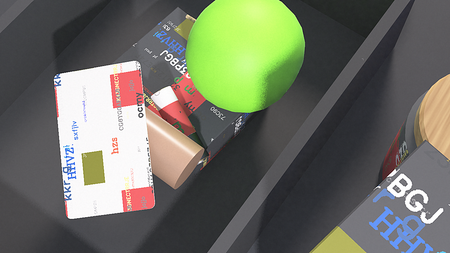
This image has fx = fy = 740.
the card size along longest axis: 3.4 inches
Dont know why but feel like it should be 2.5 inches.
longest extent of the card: 3.4 inches
